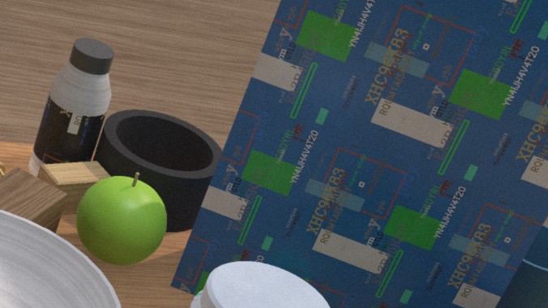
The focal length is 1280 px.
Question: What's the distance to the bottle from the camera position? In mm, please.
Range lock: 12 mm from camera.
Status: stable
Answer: It looks closer to 914 mm, so I'd double-check that 12 mm.

